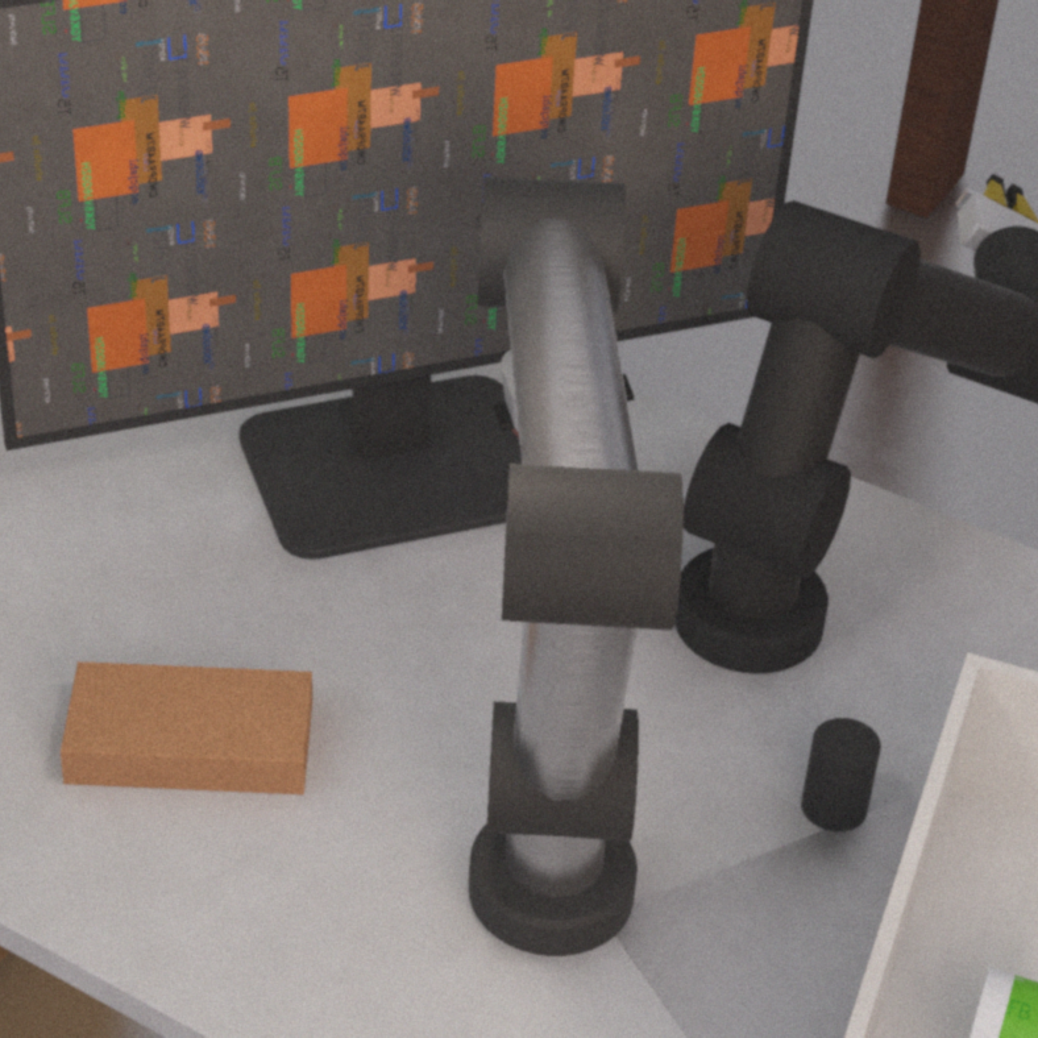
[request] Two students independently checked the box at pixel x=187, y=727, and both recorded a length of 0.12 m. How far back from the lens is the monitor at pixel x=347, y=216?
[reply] The camera is 1.32 m from the monitor at pixel x=347, y=216.
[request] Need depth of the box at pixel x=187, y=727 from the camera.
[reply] The depth is 1.26 m.
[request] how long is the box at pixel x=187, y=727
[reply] Based on your figure, 0.12 m.
